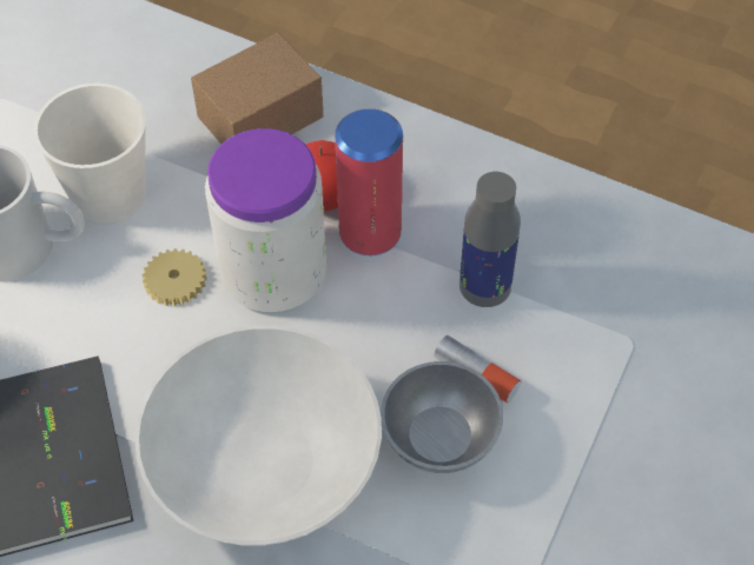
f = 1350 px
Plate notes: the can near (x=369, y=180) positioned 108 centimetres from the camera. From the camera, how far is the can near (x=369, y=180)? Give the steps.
Distance from the camera ~ 108.0 cm (given)
So the depth is 108.0 cm.
